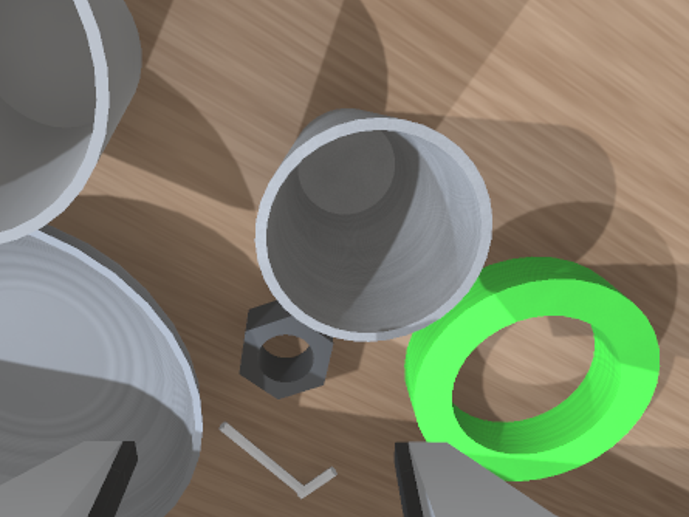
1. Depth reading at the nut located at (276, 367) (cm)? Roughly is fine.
26 centimetres
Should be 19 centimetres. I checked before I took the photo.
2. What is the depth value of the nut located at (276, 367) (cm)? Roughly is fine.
19 centimetres
